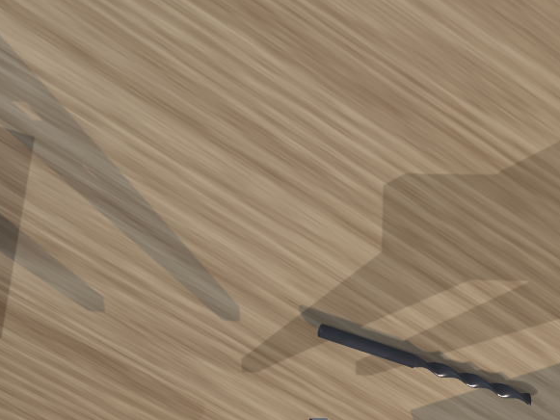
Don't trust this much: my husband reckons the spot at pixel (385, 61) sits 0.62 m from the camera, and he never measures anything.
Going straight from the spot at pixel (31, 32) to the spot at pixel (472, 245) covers 0.111 m.
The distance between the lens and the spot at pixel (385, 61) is 0.111 m.
